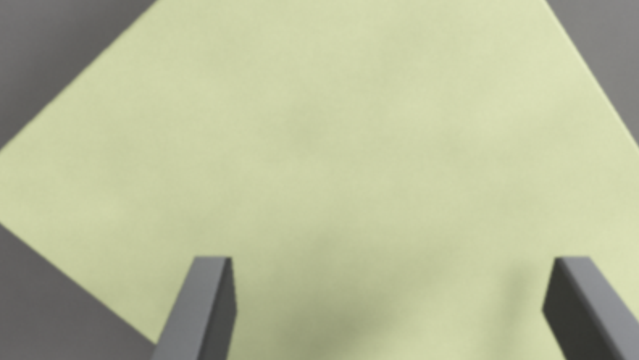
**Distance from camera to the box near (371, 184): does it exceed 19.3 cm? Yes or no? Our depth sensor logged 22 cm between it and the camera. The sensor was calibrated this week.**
Yes.

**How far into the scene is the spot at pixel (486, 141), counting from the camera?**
21.1 cm.

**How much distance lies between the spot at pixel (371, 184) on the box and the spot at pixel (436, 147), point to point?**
3.1 cm.

